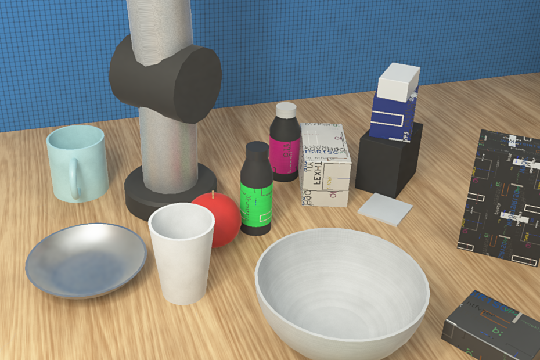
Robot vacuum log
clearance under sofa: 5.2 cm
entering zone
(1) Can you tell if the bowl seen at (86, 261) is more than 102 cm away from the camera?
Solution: no
